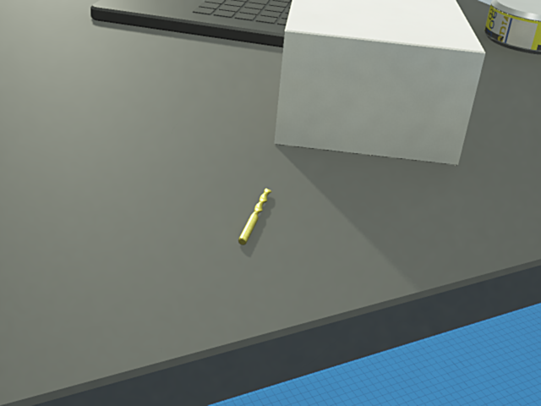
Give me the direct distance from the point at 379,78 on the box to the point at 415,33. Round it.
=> Looks like 4 cm.
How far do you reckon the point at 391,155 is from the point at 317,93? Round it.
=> About 6 cm apart.
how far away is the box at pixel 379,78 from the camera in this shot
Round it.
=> About 40 cm from the camera.
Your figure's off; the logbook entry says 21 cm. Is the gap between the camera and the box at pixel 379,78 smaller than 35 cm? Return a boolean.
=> True
